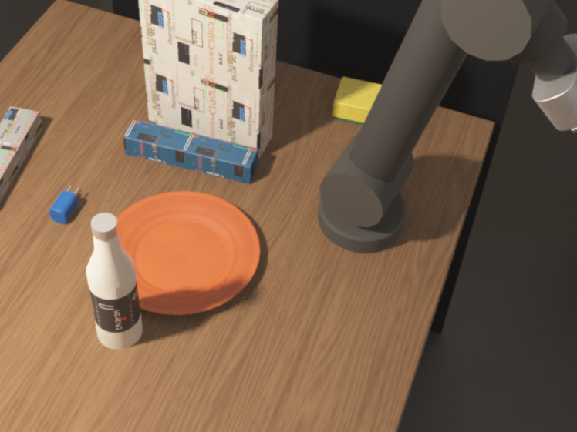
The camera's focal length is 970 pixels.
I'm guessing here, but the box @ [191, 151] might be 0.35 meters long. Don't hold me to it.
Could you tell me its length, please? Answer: 0.21 meters
